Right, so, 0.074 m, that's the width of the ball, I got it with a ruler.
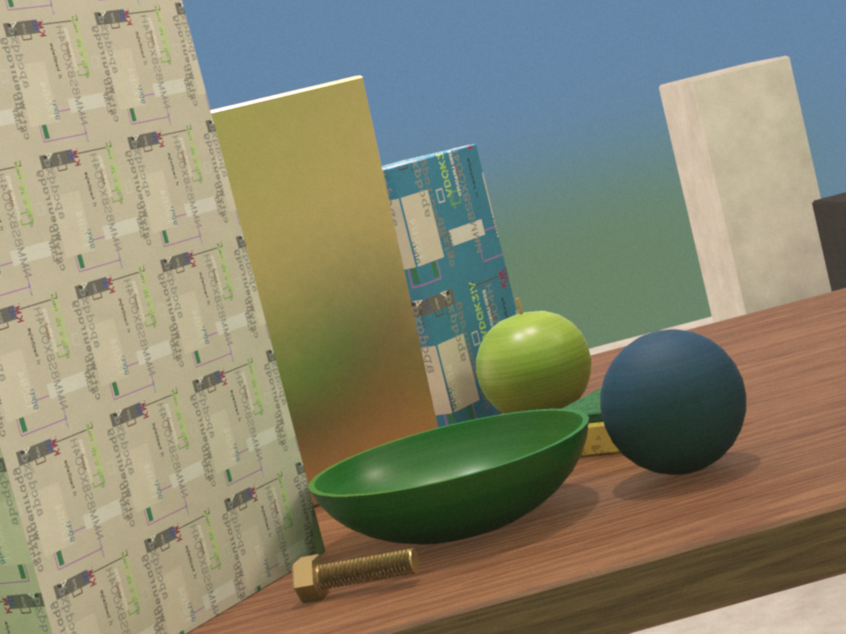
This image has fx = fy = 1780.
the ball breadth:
0.074 m
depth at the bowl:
0.873 m
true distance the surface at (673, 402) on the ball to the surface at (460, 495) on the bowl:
0.119 m
